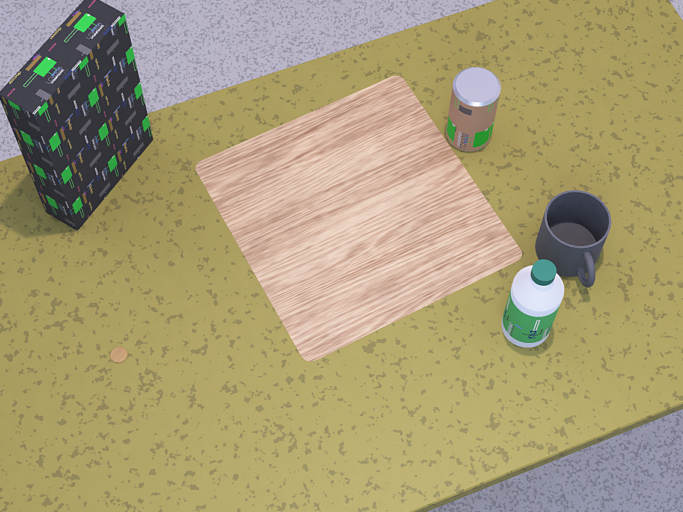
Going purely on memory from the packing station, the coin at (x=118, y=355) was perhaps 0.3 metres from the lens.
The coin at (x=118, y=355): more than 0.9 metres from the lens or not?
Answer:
yep
